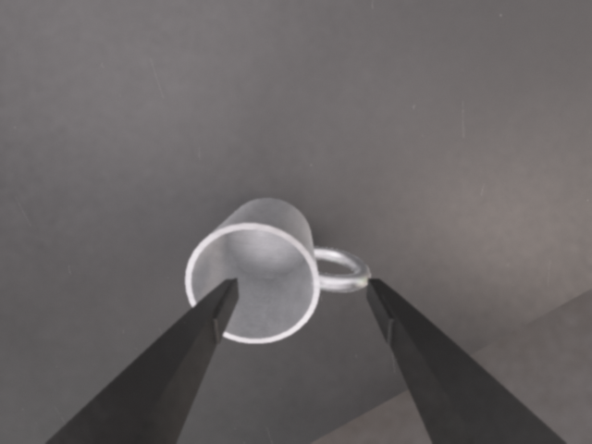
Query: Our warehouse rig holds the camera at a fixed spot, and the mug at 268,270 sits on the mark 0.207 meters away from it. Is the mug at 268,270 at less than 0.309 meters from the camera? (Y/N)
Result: Y
